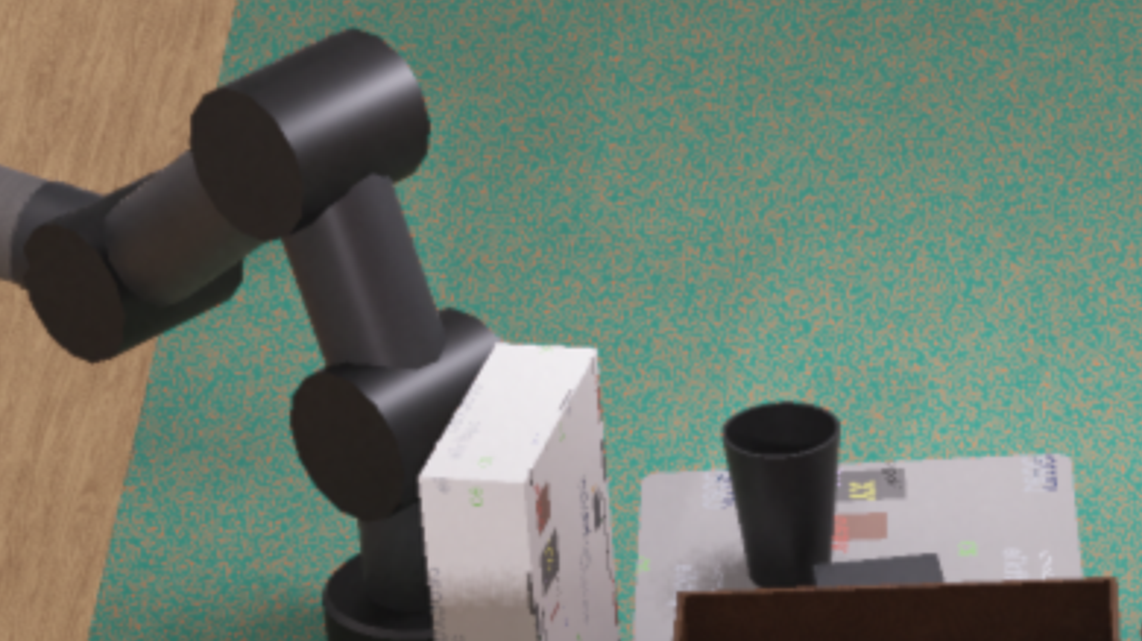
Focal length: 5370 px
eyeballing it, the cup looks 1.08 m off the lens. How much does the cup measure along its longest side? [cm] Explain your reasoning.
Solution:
Depth ≈ 337.5 cm
Endpoints: (780, 402), (780, 586)
Size in the image = 586 − 402 = 184 px
True size = depth × size in the image / focal length = 337.5 × 184 / 5370 = 11.6 cm
